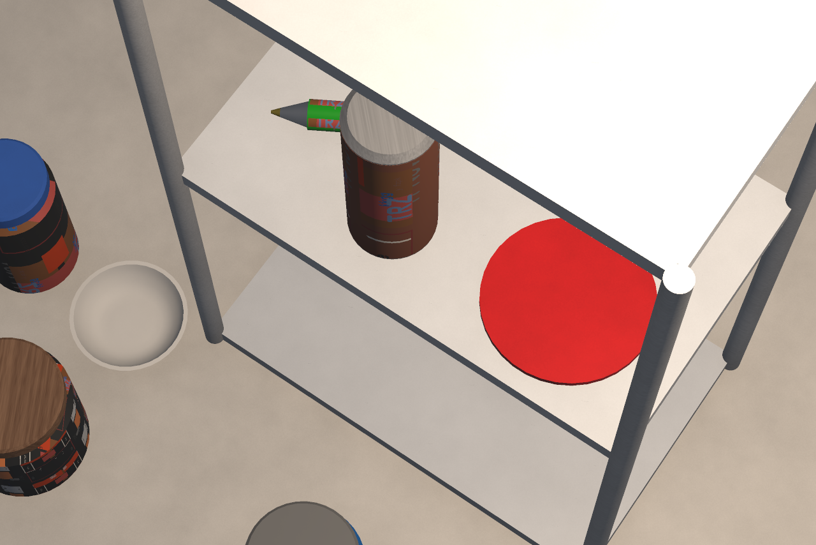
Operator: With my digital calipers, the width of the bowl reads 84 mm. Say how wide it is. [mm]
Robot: 84 mm.
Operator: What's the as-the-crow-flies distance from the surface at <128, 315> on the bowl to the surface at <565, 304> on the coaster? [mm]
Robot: 416 mm.
